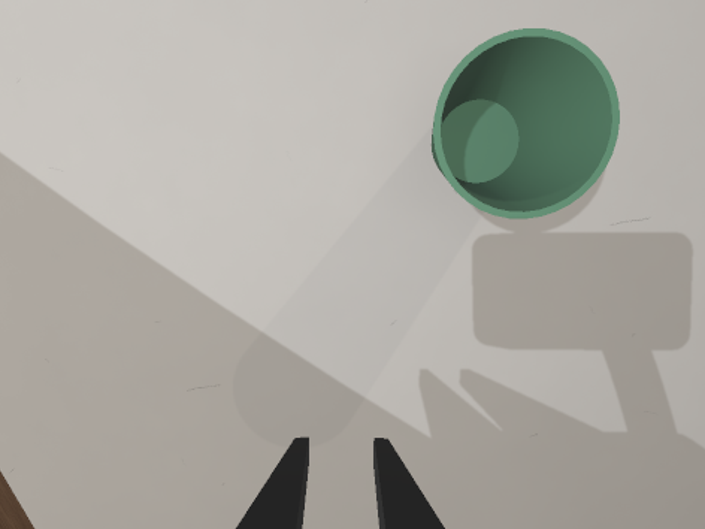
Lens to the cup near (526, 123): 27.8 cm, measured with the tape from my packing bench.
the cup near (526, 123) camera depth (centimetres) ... 27.8
